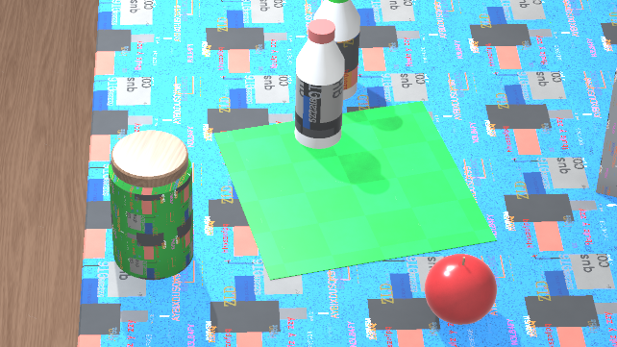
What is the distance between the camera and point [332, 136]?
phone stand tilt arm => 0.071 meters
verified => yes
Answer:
Around 2.12 meters.
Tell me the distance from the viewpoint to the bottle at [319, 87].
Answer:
Looks like 2.07 meters.
